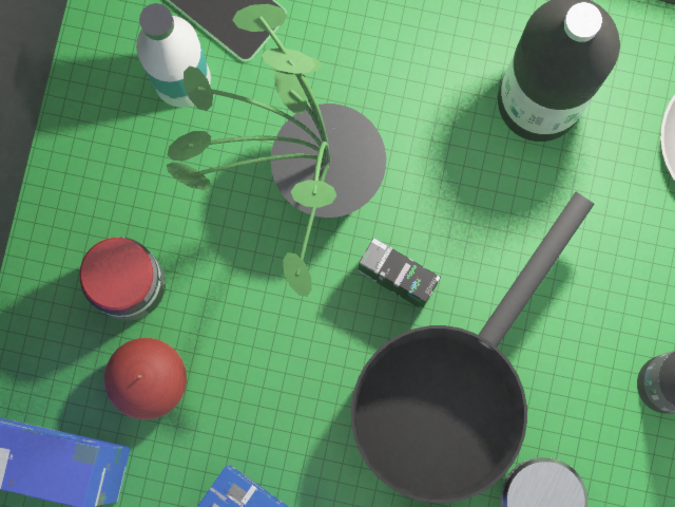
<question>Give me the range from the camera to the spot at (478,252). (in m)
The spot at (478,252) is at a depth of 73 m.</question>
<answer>I think there's been a mix-up: it looks like 1.64 m, not 73 m.</answer>
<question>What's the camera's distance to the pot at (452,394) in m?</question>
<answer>Somewhere near 1.62 m.</answer>
